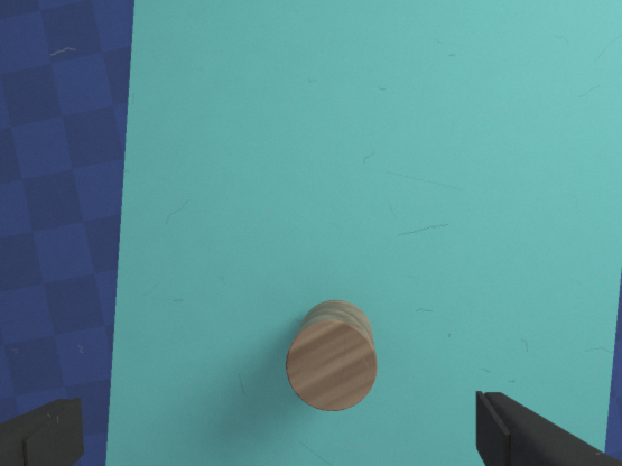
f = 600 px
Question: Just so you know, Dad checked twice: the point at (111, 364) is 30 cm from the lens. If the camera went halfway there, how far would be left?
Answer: 15 cm

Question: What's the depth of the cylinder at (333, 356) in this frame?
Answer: 23.3 cm

